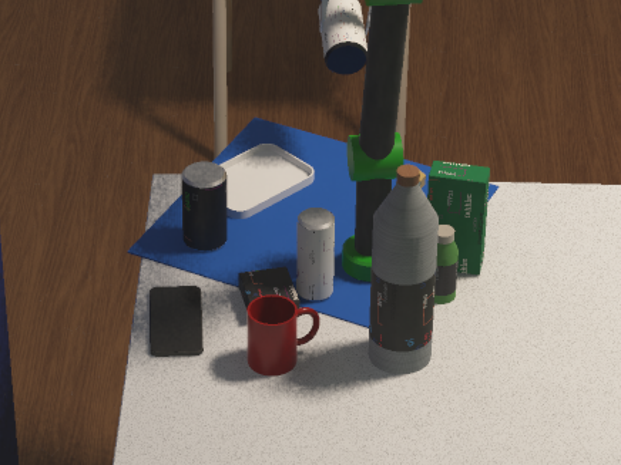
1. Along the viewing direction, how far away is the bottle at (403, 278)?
about 3.06 metres
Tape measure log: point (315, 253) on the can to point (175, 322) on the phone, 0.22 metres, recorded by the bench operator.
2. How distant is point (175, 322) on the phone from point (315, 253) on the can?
0.22 metres
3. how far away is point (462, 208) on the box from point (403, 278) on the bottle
about 0.25 metres
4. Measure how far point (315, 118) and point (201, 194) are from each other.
about 1.79 metres
